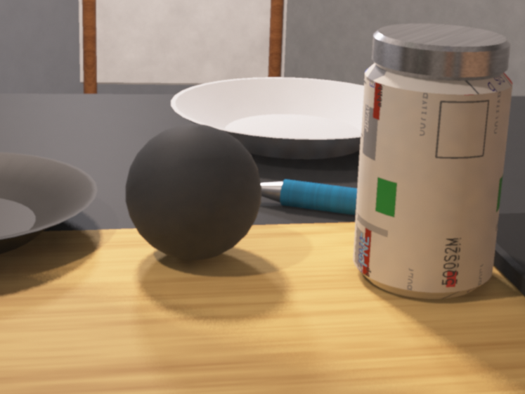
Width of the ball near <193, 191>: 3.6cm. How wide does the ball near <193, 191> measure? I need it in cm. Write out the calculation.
Physical size = 3.6 cm (as stated)
No estimate is needed, so the answer is 3.6 cm.
